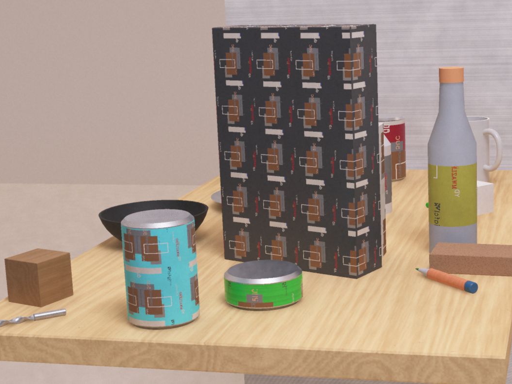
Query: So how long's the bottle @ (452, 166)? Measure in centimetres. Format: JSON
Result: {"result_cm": 21.3}
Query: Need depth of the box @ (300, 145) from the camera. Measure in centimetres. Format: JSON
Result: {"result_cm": 121.3}
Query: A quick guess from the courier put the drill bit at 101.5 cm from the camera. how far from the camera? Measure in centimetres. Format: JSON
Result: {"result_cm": 108.7}
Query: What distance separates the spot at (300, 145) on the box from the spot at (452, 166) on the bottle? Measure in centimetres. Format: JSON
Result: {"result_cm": 18.9}
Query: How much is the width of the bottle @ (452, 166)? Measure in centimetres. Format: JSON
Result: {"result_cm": 5.9}
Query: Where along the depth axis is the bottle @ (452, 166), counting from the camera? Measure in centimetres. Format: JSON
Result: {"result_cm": 125.6}
